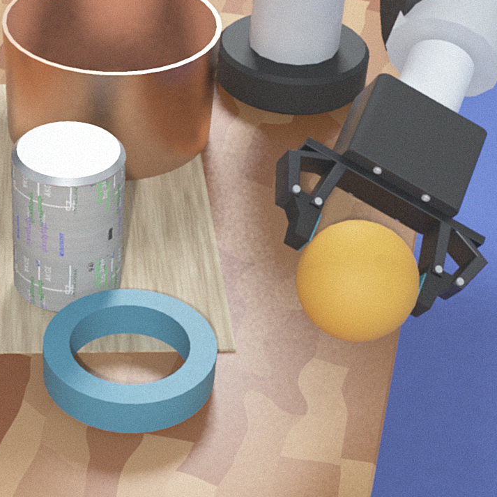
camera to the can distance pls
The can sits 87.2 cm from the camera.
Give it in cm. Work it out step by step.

Depth ~ 87.2 cm, as given
Answer: 87.2 cm
